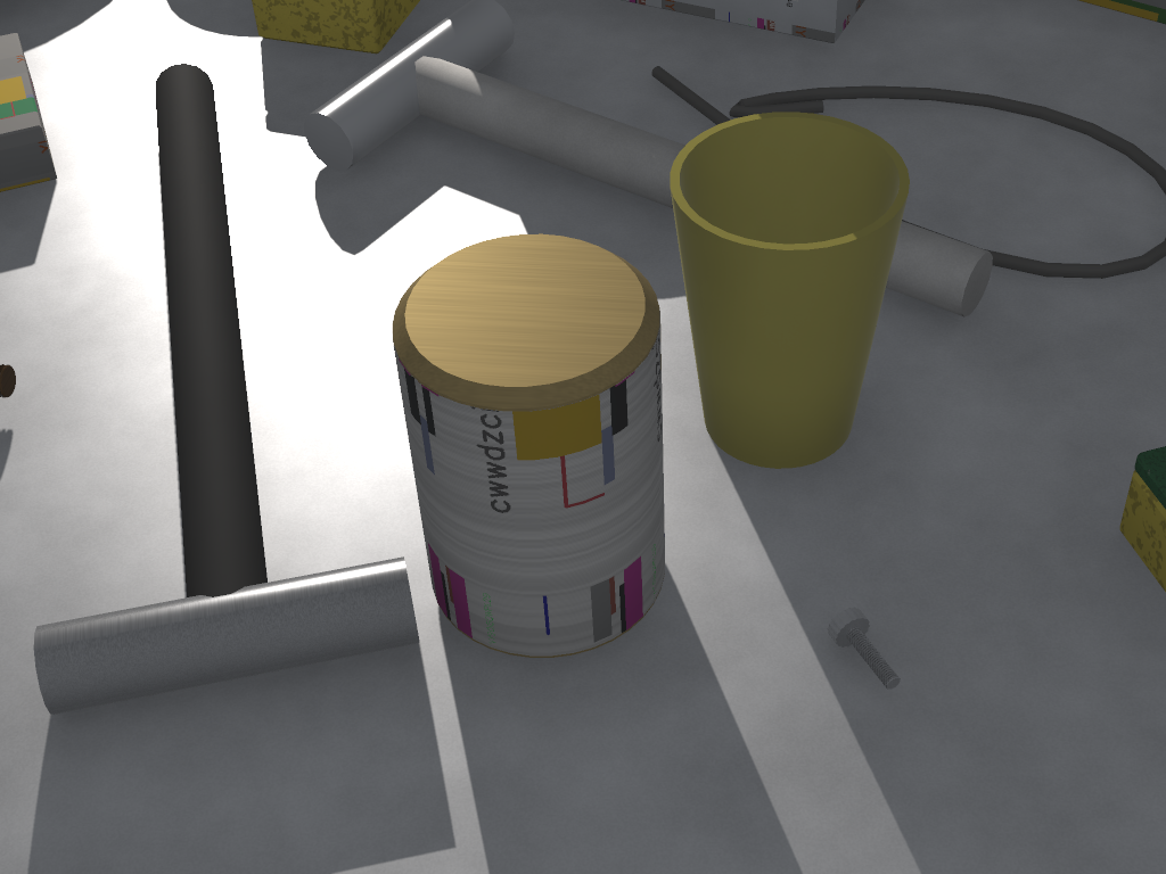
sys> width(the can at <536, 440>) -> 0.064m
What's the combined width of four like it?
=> That comes to 0.256m.
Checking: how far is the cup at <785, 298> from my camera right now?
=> That's 0.461m.
